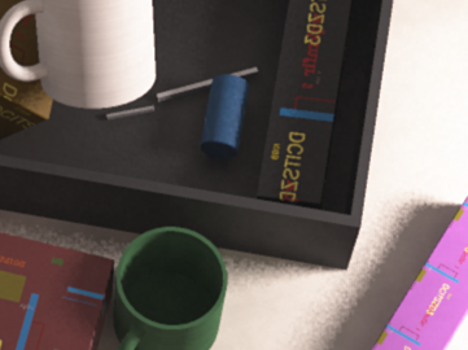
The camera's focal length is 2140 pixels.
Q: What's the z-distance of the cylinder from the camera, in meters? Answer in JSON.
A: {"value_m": 1.56}
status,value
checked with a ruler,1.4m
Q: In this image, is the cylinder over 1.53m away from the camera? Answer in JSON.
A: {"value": false}
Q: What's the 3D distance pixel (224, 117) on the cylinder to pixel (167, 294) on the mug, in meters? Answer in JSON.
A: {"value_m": 0.12}
